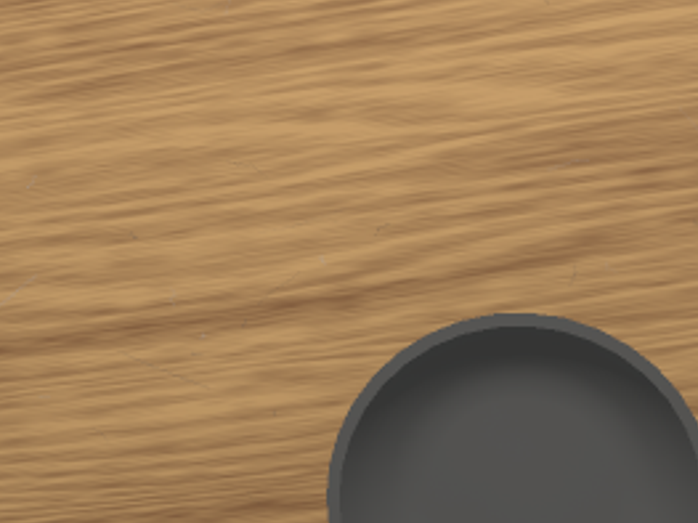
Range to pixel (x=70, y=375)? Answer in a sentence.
I'd say 242 millimetres.
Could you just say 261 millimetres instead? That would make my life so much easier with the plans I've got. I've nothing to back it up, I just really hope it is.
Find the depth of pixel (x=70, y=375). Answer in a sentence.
It's roughly 242 millimetres from the lens.
